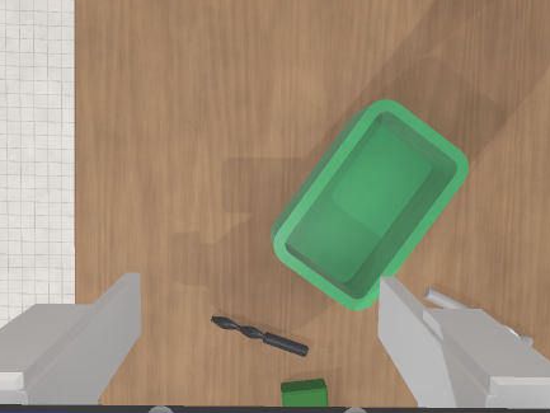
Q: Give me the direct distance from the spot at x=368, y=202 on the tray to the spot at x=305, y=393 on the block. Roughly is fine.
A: 15 centimeters
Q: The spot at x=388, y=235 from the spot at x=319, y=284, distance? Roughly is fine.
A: 7 centimeters
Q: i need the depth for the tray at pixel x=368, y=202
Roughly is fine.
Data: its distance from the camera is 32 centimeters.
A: 32 centimeters
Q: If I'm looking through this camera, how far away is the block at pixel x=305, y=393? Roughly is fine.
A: 32 centimeters
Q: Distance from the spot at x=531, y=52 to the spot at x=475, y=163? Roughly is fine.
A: 9 centimeters
